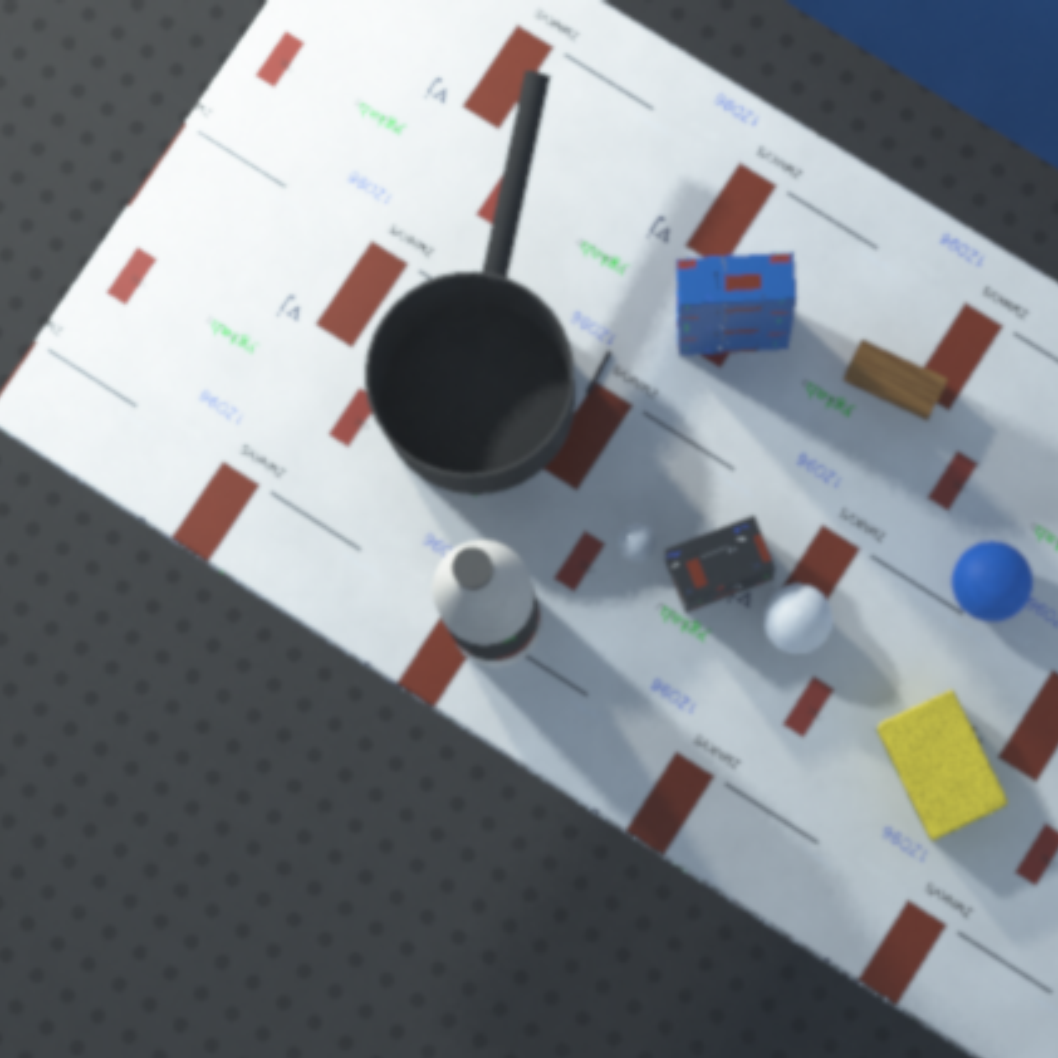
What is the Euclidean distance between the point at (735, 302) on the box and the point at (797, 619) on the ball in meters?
0.27 m
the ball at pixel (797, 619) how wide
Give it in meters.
0.05 m
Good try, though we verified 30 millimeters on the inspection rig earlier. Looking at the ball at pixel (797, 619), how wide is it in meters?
0.03 m
